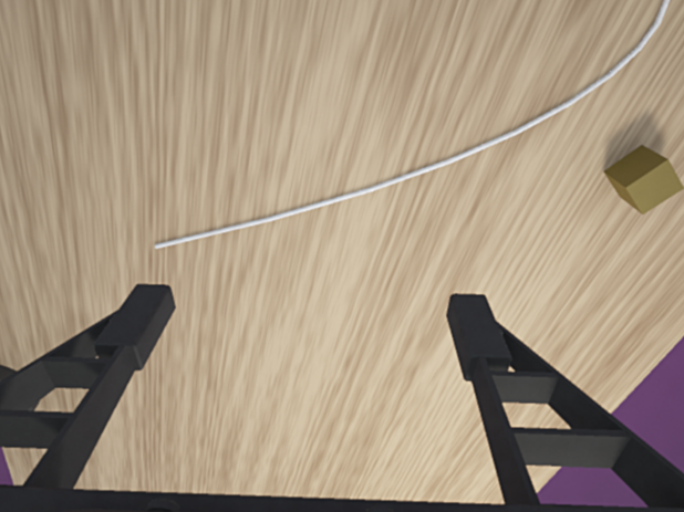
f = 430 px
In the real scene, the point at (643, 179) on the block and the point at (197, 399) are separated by 0.5 meters, point to point.
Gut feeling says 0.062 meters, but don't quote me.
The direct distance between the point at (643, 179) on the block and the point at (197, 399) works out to 0.5 meters.
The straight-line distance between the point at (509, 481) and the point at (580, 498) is 2.74 meters.
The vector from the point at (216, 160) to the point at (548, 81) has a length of 0.263 meters.
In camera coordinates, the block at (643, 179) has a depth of 0.333 meters.
